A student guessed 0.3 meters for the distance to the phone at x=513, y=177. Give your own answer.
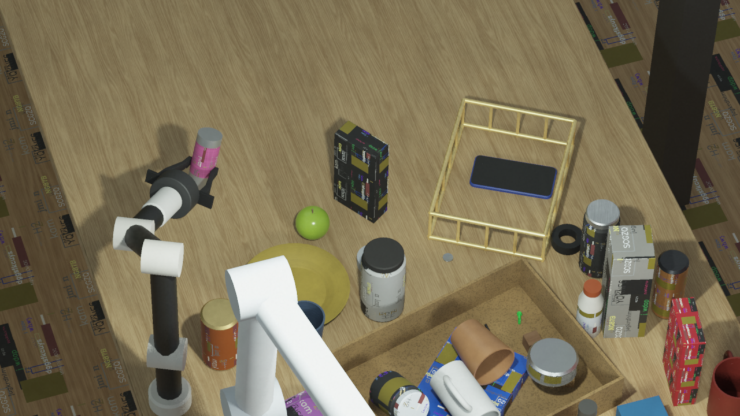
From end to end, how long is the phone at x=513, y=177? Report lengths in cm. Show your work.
Depth ~ 525.2 cm
Edges: (472, 170), (554, 183)
Apparent span = sqrt((554 - 472)**2 + (183 - 170)**2) = 83 px
Focal length ~ 2970 px
True span = depth * apparent span / focal length = 525.2 * 83 / 2970 = 14.7 cm
